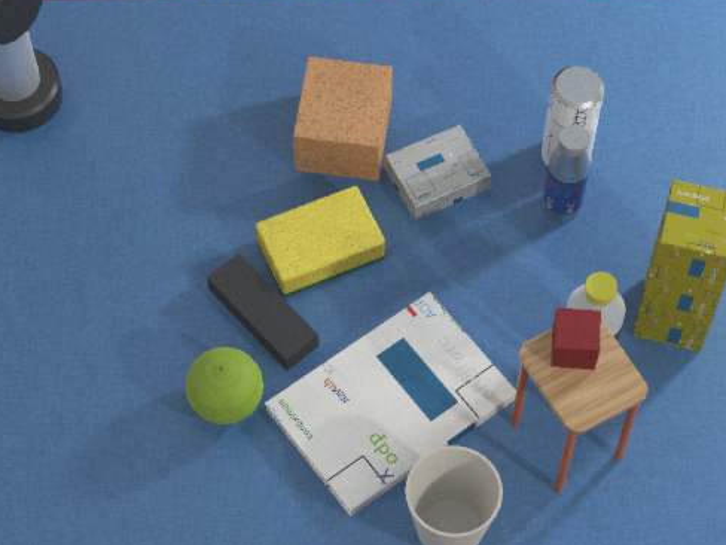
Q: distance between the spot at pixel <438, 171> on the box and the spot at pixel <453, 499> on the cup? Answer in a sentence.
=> Between the spot at pixel <438, 171> on the box and the spot at pixel <453, 499> on the cup, the distance is 1 ft.
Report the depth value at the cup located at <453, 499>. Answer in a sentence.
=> Measured from the camera, the cup located at <453, 499> is 6 ft away.
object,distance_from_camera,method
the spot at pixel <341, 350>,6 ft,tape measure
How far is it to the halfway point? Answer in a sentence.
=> Going by the figure you gave, it's 3 ft.
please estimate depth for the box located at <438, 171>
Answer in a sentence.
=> Seen from the camera, the box located at <438, 171> lies at a depth of 6 ft.
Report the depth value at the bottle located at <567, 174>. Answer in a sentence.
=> The z-distance from the camera to the bottle located at <567, 174> is 6 ft.
